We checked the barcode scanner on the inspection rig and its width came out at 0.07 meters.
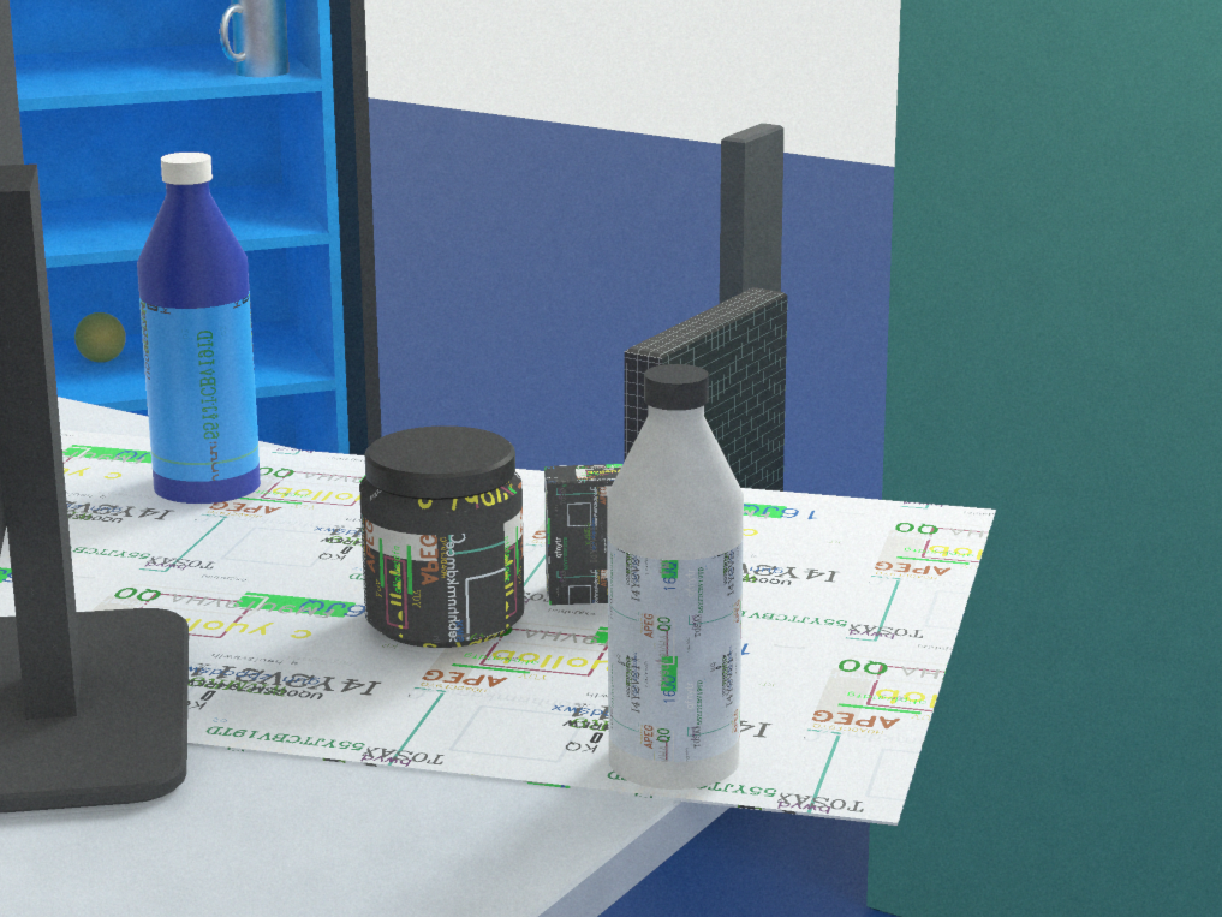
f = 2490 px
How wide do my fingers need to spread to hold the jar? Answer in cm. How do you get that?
Depth ≈ 135.2 cm
Edge pixels: (361, 538), (521, 535)
Apparent size = √((521 − 361)² + (538 − 535)²) = 160 px
Real size = depth × apparent size ÷ focal length = 135.2 × 160 ÷ 2490 = 8.7 cm
